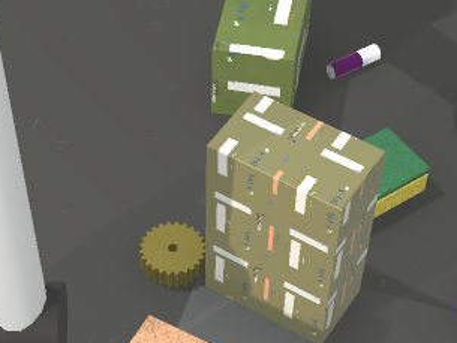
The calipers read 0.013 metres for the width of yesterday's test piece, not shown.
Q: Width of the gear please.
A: roughly 0.05 metres
